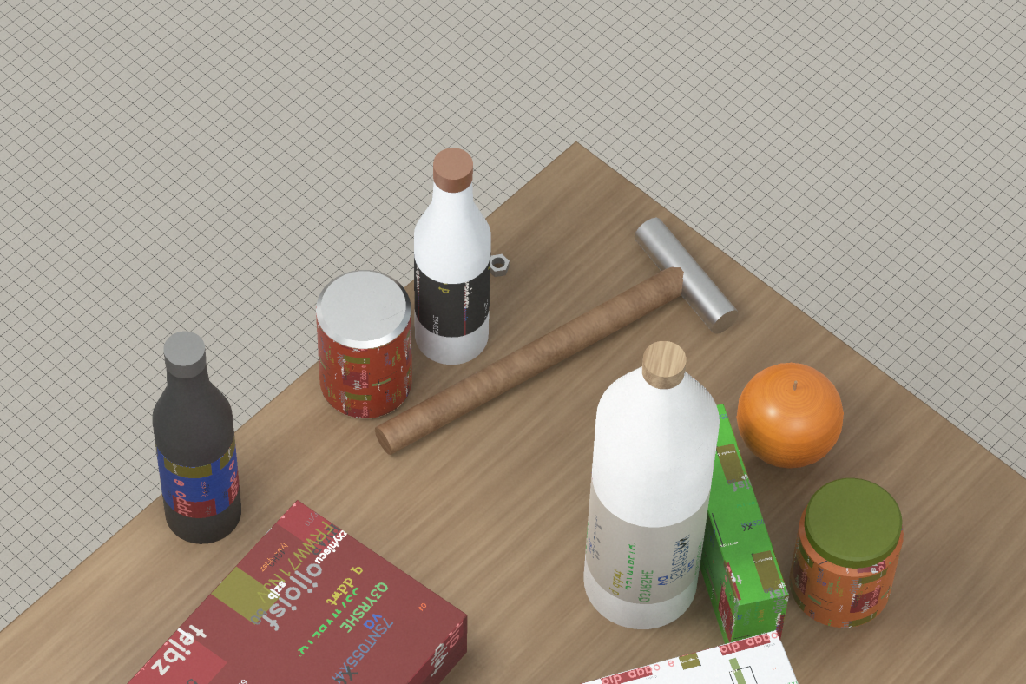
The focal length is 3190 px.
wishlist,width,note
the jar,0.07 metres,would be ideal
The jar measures 0.08 metres across.
